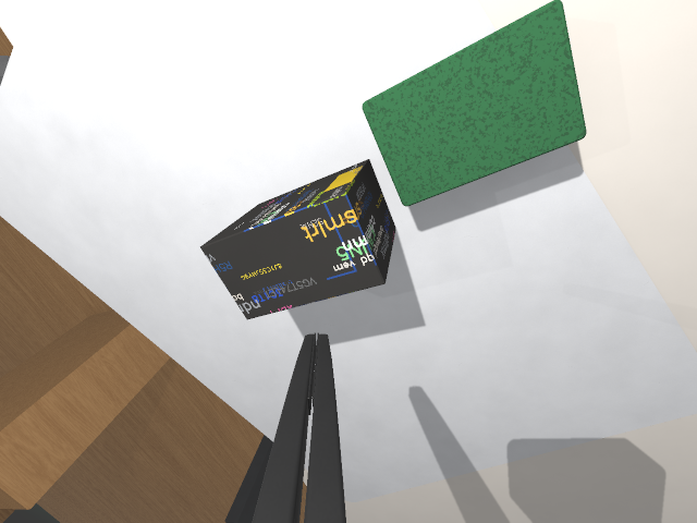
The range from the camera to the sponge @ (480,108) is 17.8 cm.
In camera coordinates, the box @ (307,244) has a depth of 18.2 cm.
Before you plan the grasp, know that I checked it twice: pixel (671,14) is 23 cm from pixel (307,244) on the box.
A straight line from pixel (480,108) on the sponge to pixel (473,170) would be 3.4 cm long.
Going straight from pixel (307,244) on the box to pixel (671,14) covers 23 cm.
